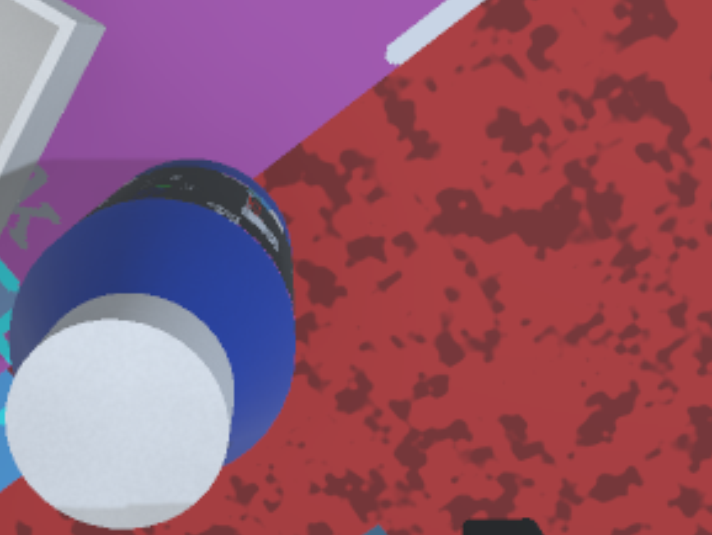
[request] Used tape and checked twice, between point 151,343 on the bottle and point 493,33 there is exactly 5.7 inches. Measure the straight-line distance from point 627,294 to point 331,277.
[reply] 3.2 inches
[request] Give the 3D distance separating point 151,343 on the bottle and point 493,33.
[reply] 5.7 inches
